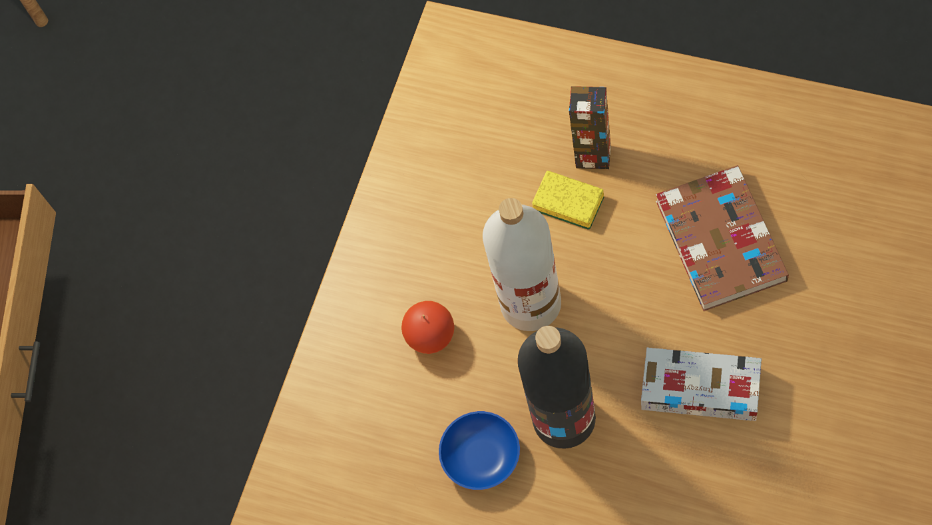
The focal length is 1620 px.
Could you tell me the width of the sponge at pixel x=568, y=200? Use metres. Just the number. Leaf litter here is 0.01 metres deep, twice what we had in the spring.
0.06
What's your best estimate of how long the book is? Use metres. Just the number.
0.19
